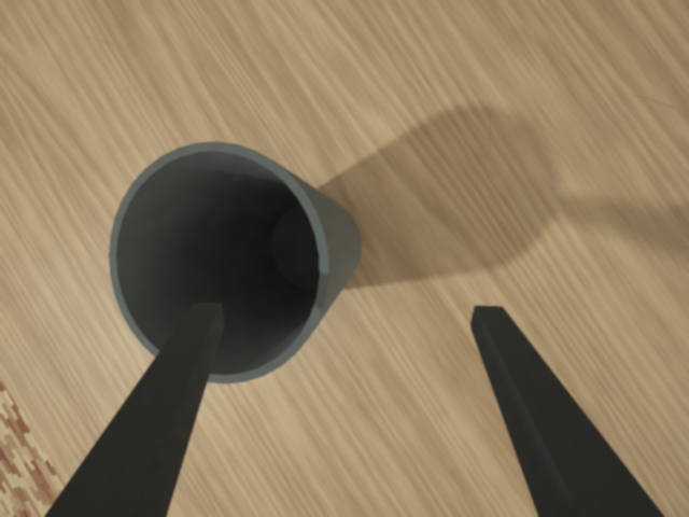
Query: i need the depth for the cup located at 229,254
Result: I'd say 21 cm.
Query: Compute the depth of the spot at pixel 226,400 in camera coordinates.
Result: Approximately 27 cm.
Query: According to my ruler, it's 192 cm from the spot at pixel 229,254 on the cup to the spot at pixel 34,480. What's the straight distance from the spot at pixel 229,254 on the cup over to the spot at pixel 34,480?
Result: Straight line: 192 cm.
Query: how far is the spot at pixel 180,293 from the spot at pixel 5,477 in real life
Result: I get 203 cm.
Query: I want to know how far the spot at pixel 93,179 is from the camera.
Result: It's 29 cm away.
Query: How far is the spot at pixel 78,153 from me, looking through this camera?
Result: That's 29 cm.
